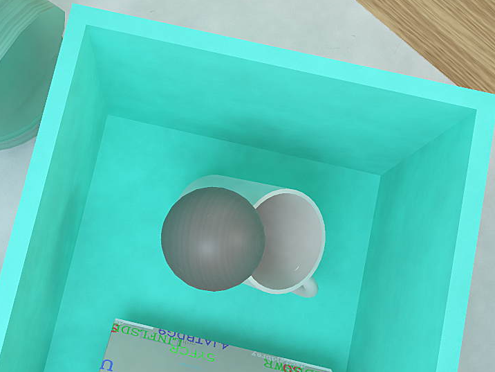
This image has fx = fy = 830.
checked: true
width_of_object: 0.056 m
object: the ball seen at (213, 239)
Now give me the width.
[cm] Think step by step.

True size ≈ 5.6 cm (as stated)
No estimate is needed, so the answer is 5.6 cm.
